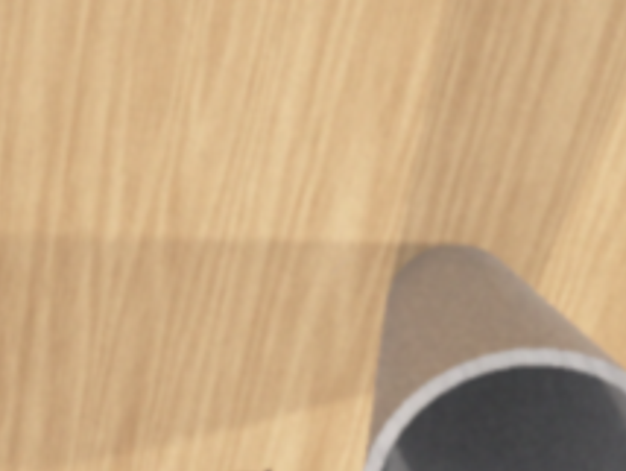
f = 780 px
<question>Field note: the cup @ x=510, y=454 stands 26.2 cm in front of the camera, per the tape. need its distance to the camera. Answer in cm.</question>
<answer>26.2 cm</answer>
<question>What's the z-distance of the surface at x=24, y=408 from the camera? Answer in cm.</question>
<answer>About 34.3 cm</answer>
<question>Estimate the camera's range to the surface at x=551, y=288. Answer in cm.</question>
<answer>About 31.8 cm</answer>
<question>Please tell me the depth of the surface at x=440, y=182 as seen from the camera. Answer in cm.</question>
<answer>About 31 cm</answer>
